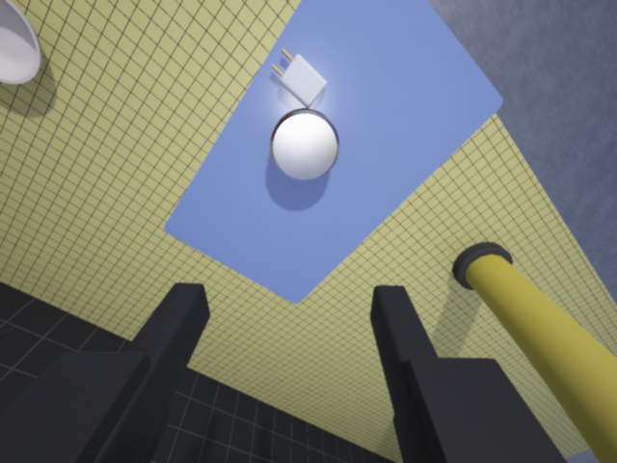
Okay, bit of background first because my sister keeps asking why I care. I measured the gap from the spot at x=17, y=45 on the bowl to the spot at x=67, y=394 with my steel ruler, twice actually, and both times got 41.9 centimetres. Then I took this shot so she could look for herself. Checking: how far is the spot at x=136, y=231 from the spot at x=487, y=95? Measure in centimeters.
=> about 52.1 centimetres
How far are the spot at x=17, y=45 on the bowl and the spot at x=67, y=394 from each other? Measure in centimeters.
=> 41.9 centimetres
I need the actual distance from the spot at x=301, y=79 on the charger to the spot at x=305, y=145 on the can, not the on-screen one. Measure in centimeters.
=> about 7.2 centimetres
